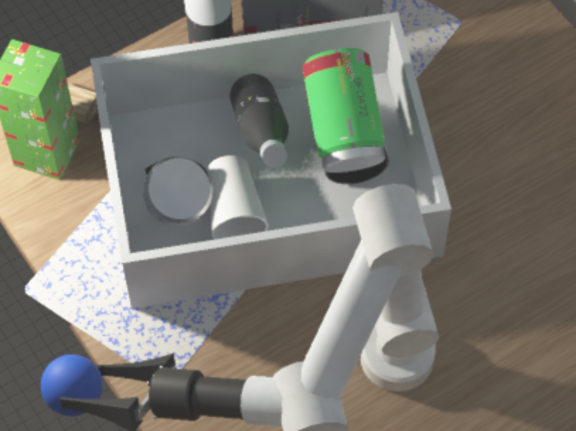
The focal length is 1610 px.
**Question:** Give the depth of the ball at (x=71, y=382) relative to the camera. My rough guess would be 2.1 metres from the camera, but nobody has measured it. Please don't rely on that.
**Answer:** 1.8 metres.

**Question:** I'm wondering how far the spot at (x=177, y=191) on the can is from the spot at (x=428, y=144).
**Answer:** 0.32 metres.

